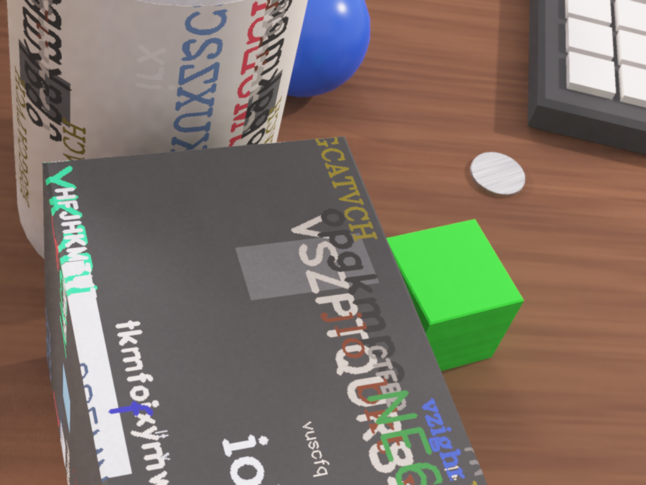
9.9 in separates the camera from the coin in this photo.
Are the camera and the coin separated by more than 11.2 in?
No.
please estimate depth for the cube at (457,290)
8 in.
